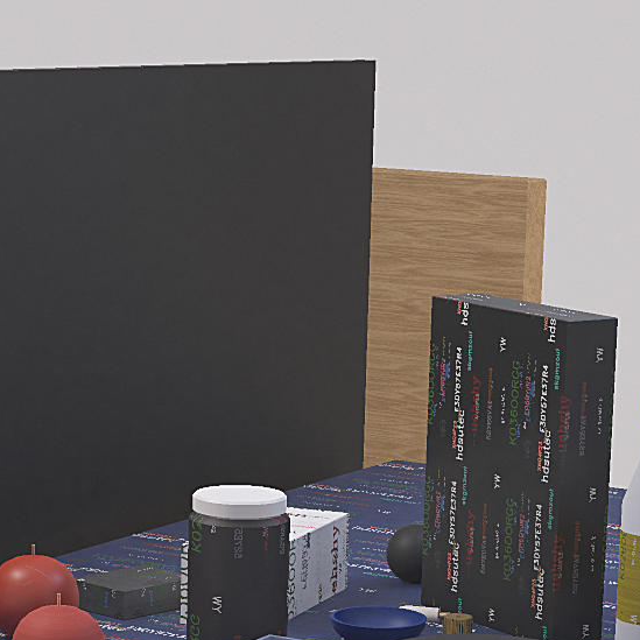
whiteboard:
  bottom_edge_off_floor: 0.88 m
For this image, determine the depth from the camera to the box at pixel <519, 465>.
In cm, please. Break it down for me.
Actual span ≈ 28.9 cm
Opposite edges: (508, 634), (525, 301)
Span in pixels = sqrt((525 - 508)^2 + (634 - 301)^2) = 333 px
Focal length ≈ 2700 px
Distance from the camera = focal length * actual span / span in pixels = 2700 * 28.9 / 333 = 234.3 cm
